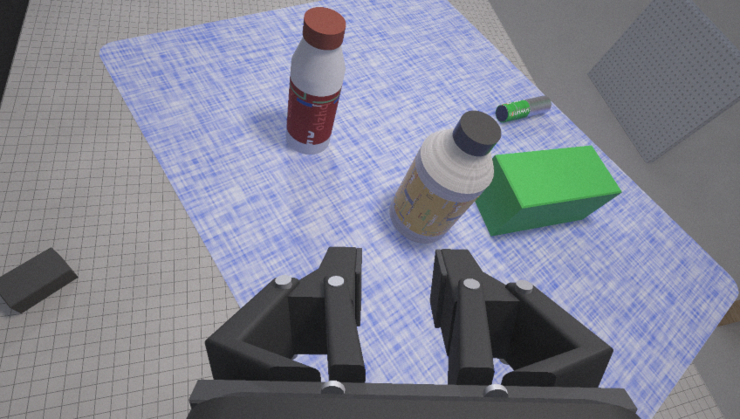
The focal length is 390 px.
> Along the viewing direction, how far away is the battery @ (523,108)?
45.2 cm
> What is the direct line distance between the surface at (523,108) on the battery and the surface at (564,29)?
227.3 cm
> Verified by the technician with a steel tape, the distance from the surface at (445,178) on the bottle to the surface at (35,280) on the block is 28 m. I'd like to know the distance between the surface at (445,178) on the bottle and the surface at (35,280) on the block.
28 m can't be right. It looks like about 28.1 cm.
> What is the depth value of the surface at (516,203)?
33.4 cm
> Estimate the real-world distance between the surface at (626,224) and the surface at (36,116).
57.5 cm
